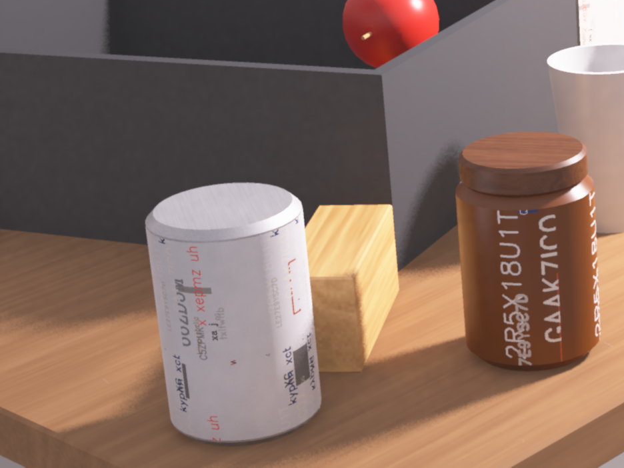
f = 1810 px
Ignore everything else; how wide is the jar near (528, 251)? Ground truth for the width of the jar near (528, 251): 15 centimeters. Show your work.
Actual size = 15.0 cm (given)
There's nothing to calculate: the width is 15.0 cm.
